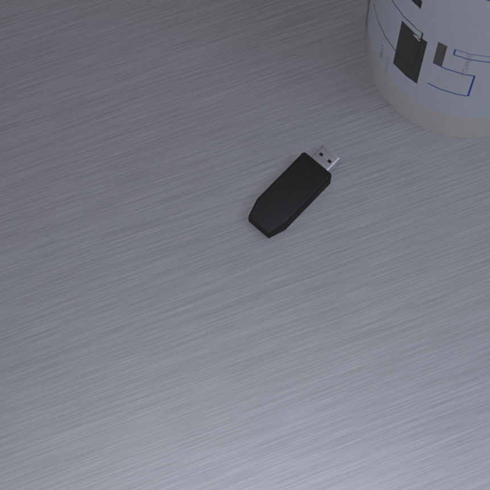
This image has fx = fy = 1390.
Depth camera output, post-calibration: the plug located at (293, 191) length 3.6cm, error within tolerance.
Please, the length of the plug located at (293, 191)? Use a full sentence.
The longest visible dimension of the plug located at (293, 191) is 3.6cm.
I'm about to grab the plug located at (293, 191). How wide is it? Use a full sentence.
Edge to edge, the plug located at (293, 191) spans 1.3cm.
